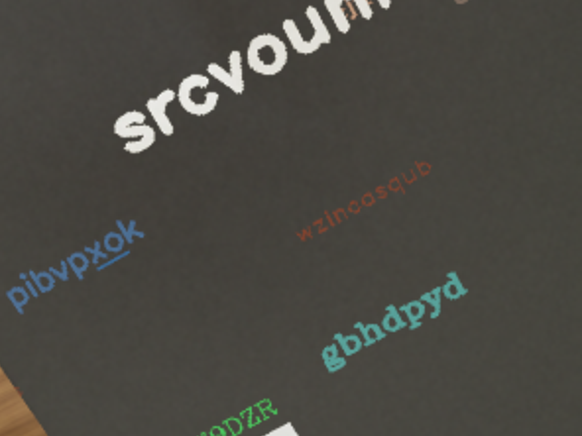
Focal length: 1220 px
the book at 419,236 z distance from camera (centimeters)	20.7
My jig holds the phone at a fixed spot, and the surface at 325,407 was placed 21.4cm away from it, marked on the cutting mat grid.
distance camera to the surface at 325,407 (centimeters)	21.4
